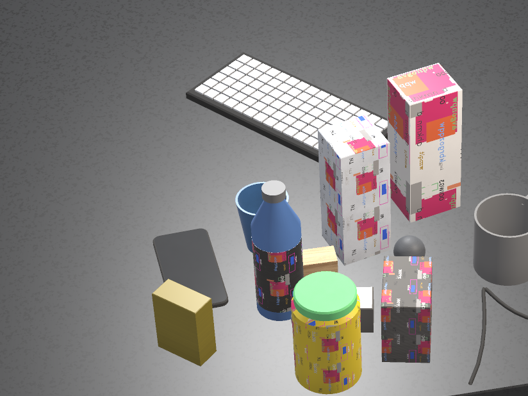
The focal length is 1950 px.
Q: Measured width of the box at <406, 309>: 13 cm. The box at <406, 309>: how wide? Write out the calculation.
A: True size = 13.0 cm (as stated)
No estimate is needed, so the answer is 13.0 cm.
